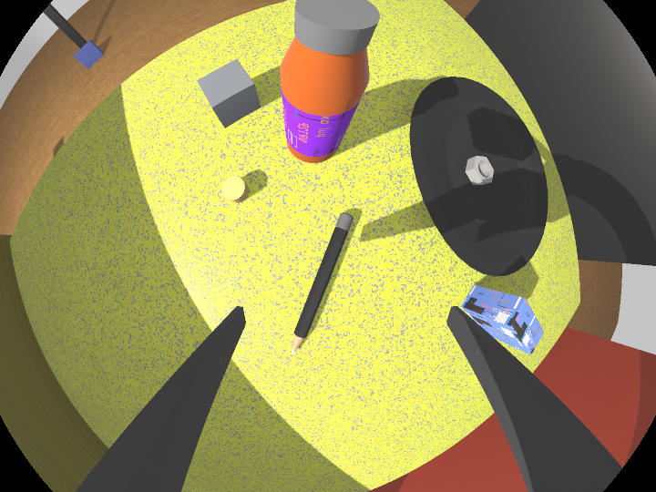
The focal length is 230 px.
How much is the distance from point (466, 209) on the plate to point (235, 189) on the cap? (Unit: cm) Straight line: 20 cm.
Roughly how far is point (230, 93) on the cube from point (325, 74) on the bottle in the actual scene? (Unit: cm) Straight line: 10 cm.
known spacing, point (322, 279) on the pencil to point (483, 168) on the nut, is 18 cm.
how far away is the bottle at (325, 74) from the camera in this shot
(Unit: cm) The depth is 7 cm.
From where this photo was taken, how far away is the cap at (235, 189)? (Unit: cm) Depth: 14 cm.
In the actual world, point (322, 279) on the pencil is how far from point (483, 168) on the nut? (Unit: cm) 18 cm
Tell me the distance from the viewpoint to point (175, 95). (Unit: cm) It's 15 cm away.
